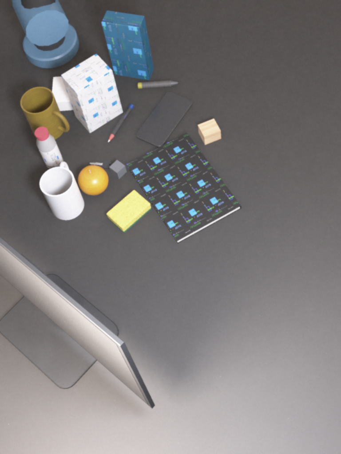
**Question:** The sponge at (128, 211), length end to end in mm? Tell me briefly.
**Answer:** It comes to about 88 millimetres.

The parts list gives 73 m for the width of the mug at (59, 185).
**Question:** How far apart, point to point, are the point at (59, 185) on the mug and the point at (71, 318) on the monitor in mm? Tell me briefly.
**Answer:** approx 536 millimetres

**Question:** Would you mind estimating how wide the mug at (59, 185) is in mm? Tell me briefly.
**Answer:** 73 m can't be right. It looks like about 73 millimetres.

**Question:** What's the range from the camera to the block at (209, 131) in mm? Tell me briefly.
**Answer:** That's 1594 millimetres.

